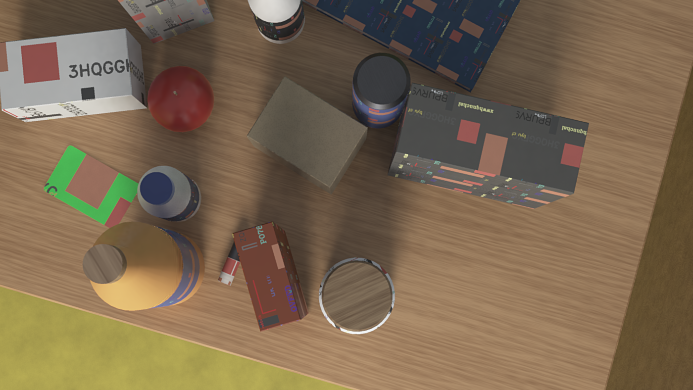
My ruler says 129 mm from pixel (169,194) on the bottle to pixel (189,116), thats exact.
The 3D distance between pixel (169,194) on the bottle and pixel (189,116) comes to 129 mm.
